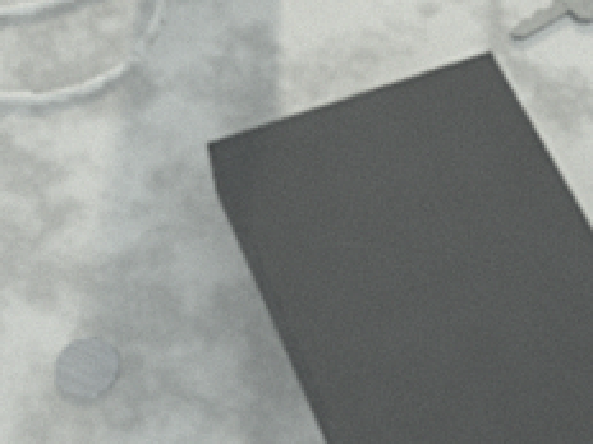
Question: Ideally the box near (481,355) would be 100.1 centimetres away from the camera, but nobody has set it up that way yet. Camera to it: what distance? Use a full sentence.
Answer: The camera sees the box near (481,355) at a depth of 22.1 centimetres.

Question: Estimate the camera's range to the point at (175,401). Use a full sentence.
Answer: The point at (175,401) sits 24.9 centimetres from the camera.

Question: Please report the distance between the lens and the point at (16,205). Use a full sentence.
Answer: Measured from the camera, the point at (16,205) is 27.6 centimetres away.

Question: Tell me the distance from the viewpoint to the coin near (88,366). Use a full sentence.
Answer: Along the camera's viewing axis, the coin near (88,366) is 25.2 centimetres out.

